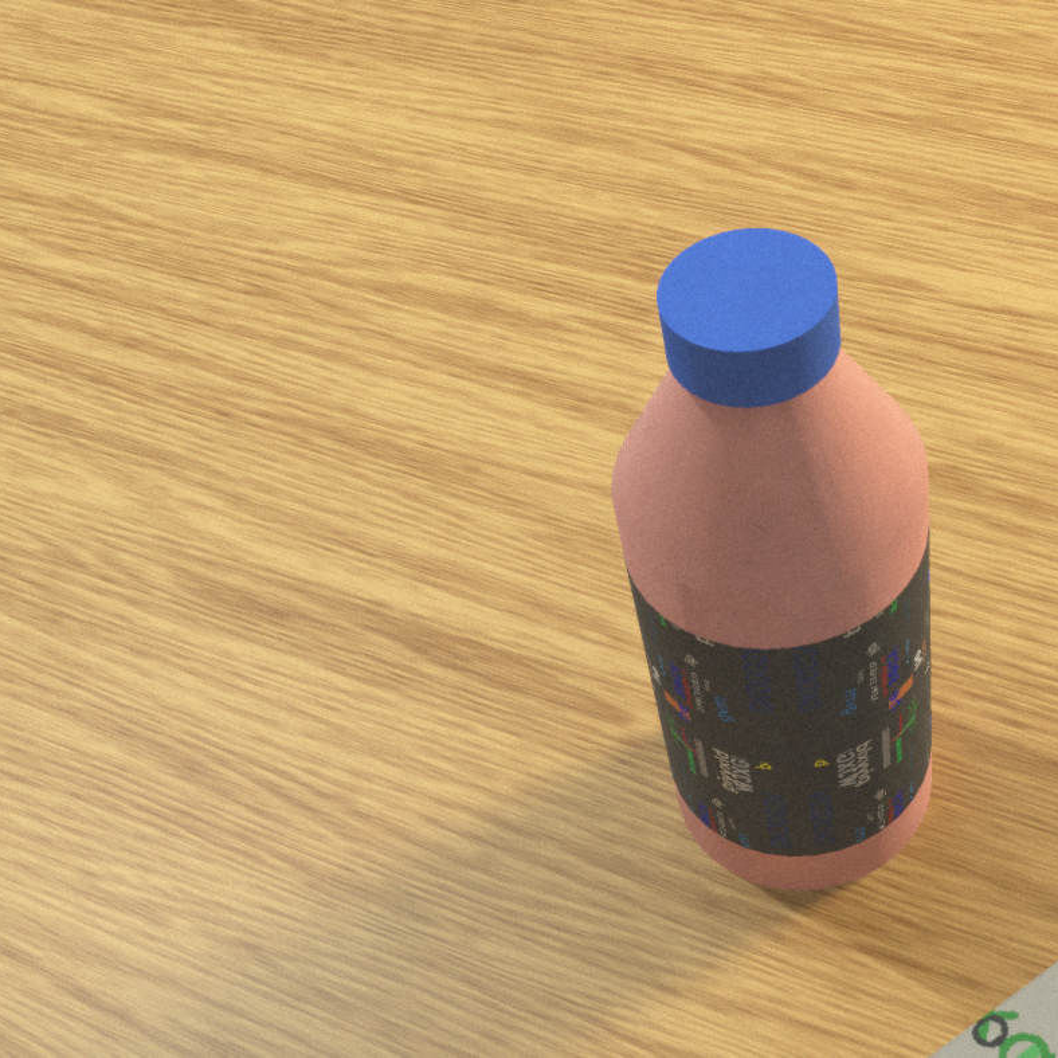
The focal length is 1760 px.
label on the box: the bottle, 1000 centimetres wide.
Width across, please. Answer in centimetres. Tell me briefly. 1000 centimetres can't be right. It looks like about 5.5 centimetres.
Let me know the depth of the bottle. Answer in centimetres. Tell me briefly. Around 30.5 centimetres.
